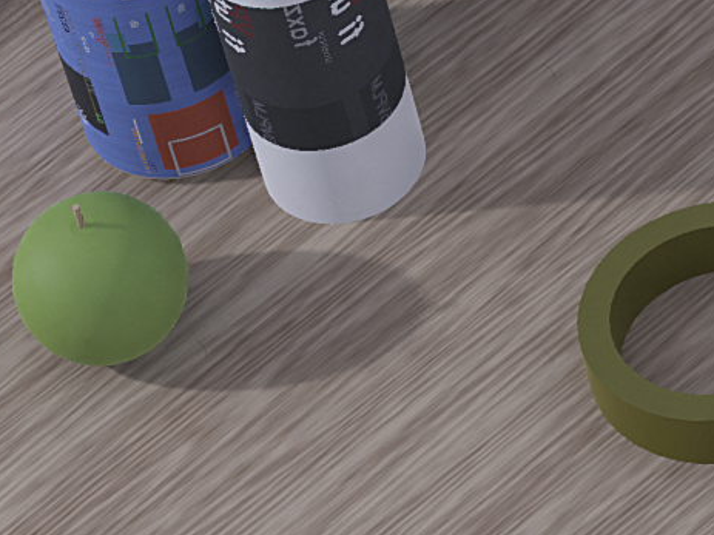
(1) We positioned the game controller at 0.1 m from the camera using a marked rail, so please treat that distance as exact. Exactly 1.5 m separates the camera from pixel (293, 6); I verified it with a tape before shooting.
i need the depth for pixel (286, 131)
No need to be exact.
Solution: Approx. 1.5 m
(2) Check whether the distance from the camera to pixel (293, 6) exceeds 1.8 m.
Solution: No
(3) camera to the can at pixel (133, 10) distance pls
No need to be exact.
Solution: Approx. 1.5 m
